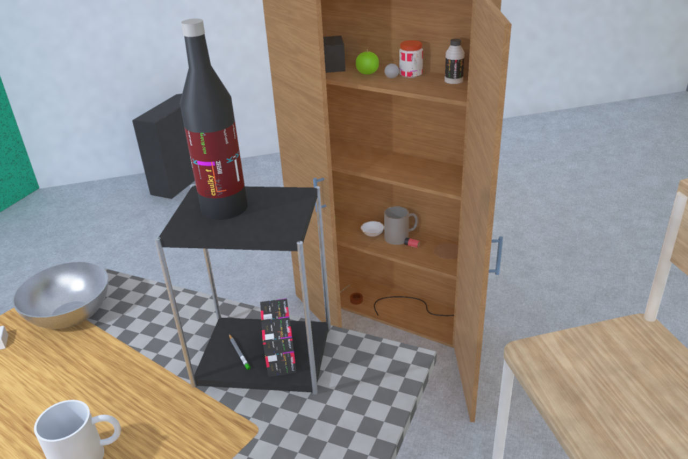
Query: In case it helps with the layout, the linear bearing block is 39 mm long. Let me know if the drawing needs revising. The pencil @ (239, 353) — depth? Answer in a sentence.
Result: The pencil @ (239, 353) is at a depth of 1179 mm.
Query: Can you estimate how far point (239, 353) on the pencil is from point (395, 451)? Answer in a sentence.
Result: The 3D distance between point (239, 353) on the pencil and point (395, 451) comes to 343 mm.
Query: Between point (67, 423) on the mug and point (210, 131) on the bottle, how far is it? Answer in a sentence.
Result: The direct distance between point (210, 131) on the bottle and point (67, 423) on the mug works out to 531 mm.
